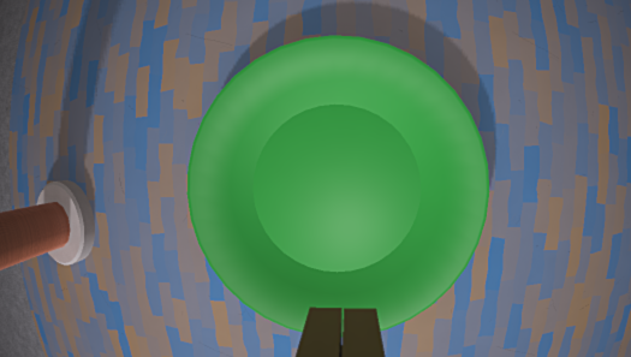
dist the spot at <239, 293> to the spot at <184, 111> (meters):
0.162
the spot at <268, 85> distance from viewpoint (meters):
0.25
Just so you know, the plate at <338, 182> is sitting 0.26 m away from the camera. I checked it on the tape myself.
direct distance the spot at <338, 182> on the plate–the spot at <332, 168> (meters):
0.011
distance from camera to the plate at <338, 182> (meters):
0.26
